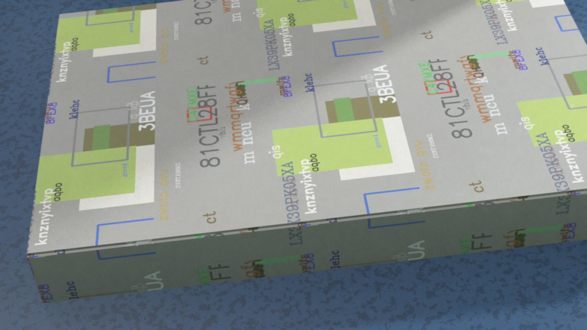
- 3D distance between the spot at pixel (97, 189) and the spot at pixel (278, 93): 0.075 m
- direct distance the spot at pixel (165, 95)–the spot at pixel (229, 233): 0.076 m
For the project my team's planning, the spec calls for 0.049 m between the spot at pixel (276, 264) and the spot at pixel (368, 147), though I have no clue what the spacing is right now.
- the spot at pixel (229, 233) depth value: 0.33 m
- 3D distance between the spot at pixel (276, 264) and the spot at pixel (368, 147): 0.051 m
